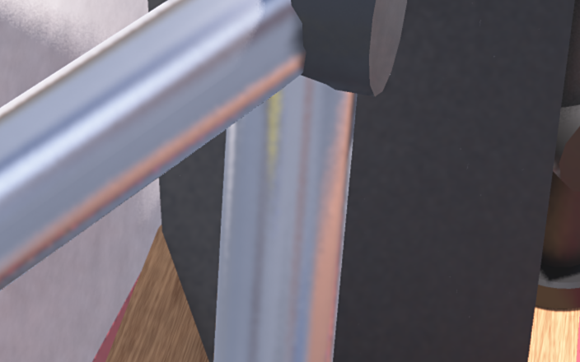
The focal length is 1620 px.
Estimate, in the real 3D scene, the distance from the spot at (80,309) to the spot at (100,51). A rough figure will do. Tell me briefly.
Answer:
Roughly 154 centimeters in a straight line.
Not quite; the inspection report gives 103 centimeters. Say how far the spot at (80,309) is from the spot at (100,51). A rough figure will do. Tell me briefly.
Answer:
I get 103 centimeters.
